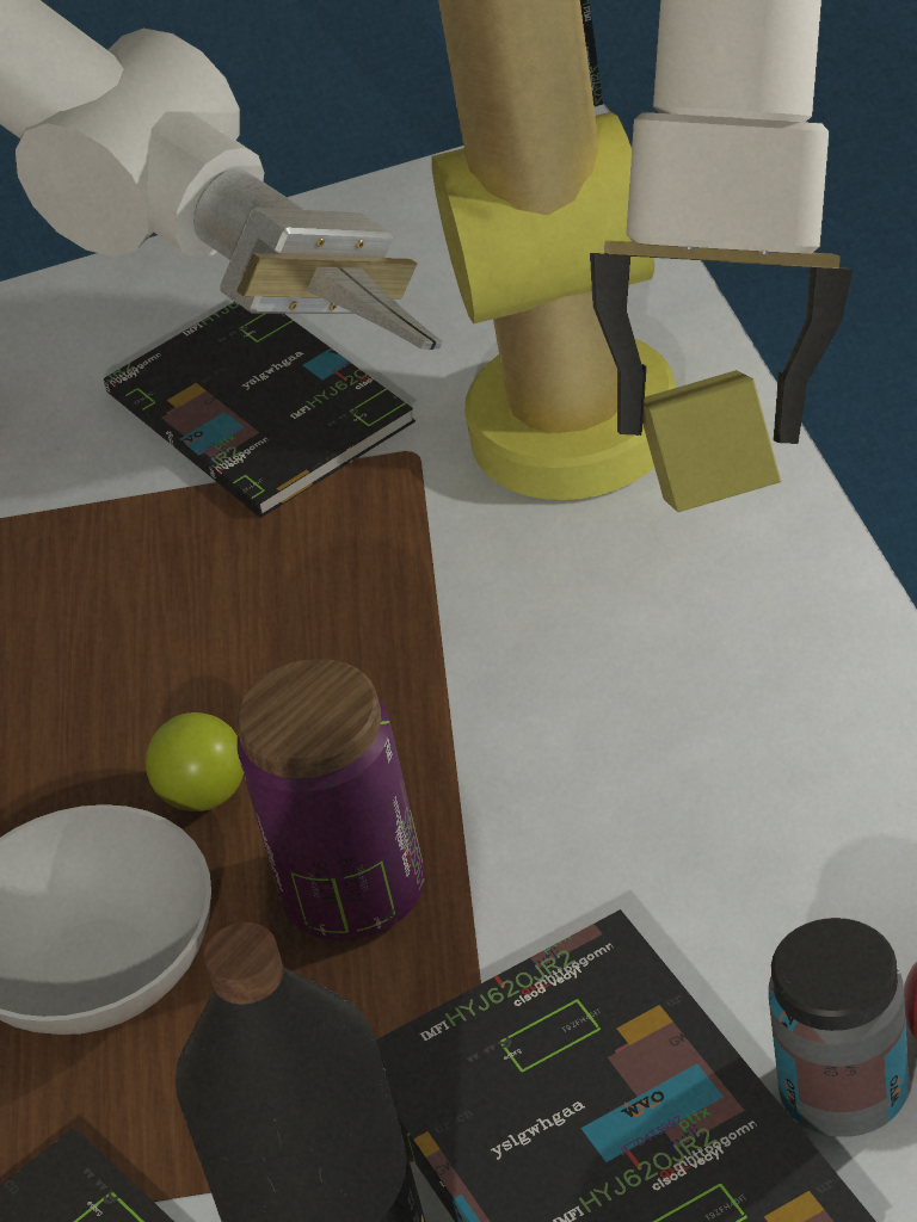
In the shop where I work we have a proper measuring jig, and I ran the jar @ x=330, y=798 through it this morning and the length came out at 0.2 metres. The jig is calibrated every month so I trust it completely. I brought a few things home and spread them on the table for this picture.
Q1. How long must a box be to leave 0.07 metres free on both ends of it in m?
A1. 0.34 metres

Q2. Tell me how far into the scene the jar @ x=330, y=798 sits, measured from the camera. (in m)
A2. about 1.86 metres

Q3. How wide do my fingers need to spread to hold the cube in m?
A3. about 0.07 metres

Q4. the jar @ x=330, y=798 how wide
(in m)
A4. about 0.1 metres

